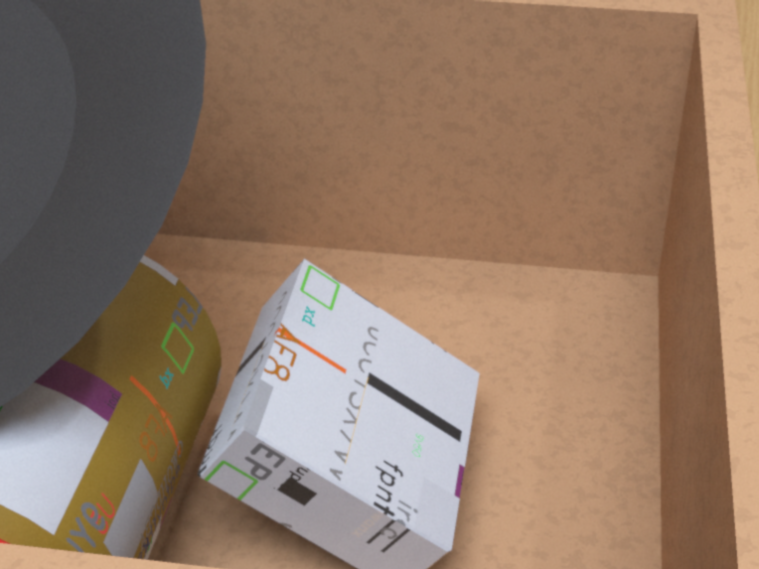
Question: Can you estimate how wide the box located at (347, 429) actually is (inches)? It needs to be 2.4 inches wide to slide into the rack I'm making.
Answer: Around 3.2 inches, I'd say.

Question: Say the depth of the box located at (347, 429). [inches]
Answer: The box located at (347, 429) sits about 15.1 inches away.

